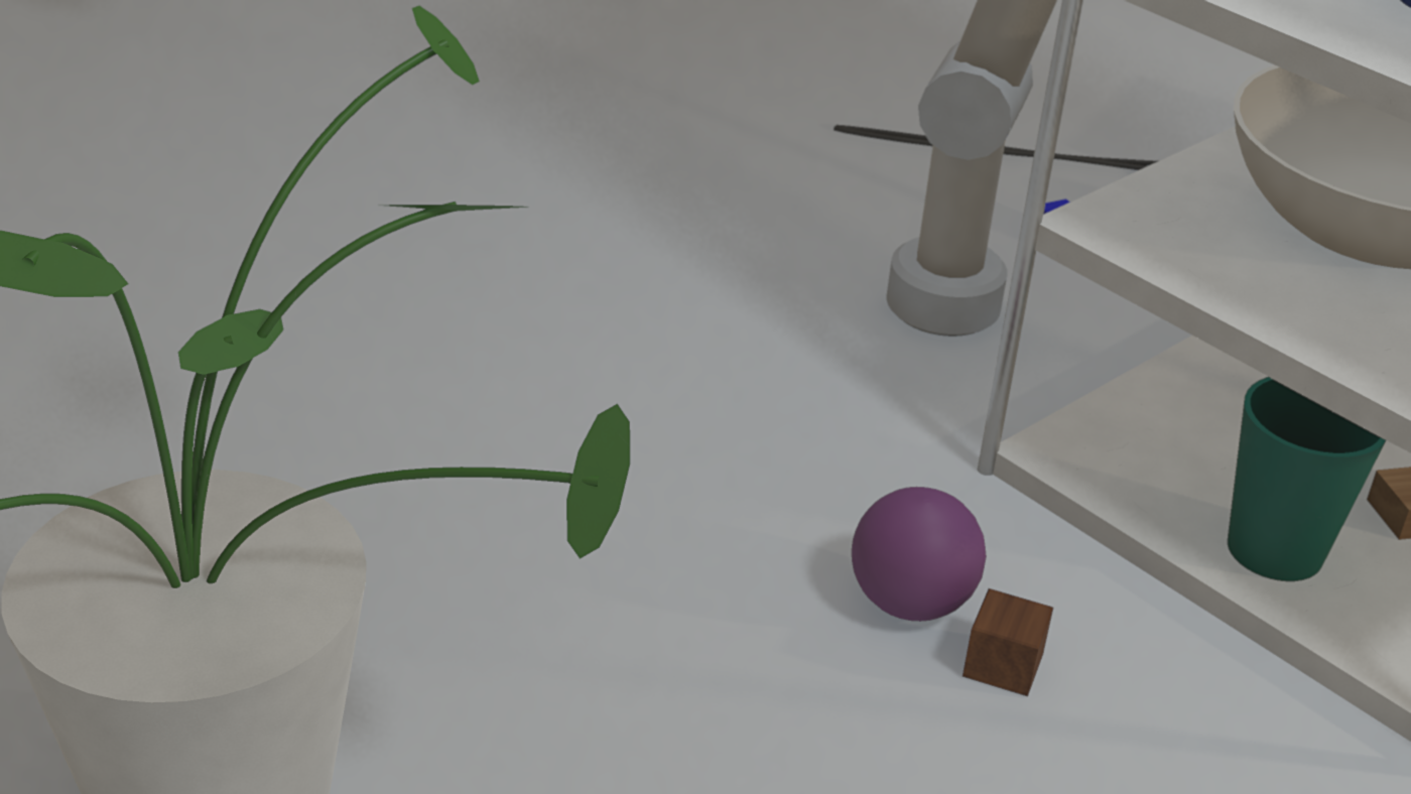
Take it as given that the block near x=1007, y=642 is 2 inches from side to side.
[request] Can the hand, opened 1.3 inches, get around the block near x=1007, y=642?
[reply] no
